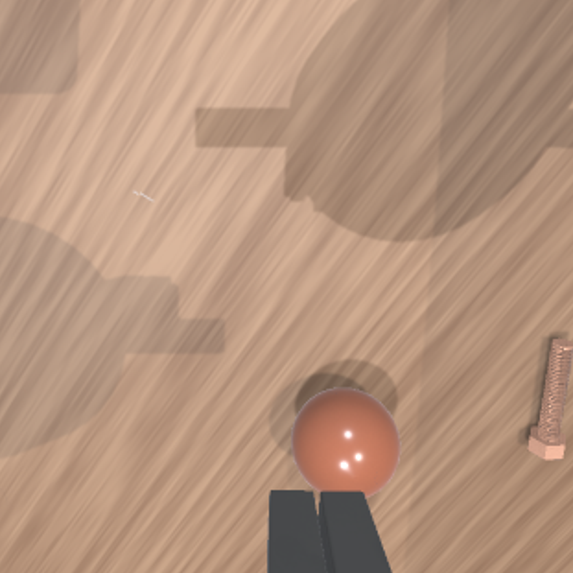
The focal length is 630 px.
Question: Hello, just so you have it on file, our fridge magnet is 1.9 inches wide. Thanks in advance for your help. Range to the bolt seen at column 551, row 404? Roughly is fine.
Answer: Roughly 10 inches.

